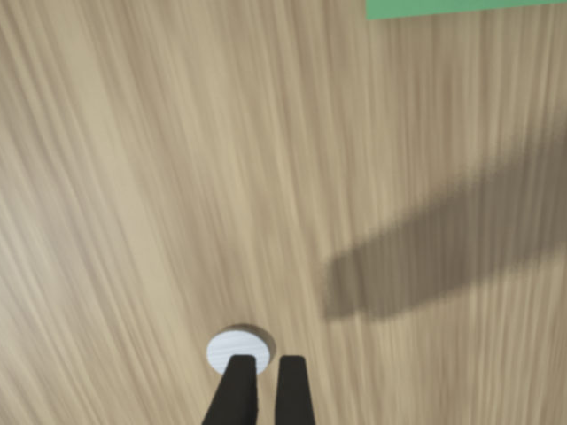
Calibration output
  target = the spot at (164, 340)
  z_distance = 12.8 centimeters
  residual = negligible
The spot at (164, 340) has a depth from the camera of 12.8 centimeters.
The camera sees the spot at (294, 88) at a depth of 9.5 centimeters.
